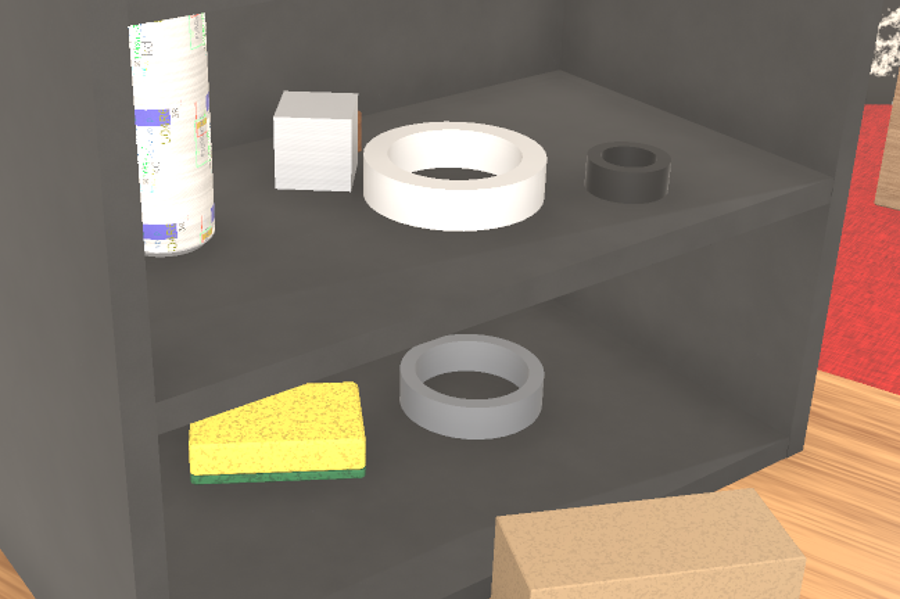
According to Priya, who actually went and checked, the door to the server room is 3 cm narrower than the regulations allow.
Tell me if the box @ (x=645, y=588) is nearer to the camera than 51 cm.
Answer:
no
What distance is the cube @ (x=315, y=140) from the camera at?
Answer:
77.5 cm
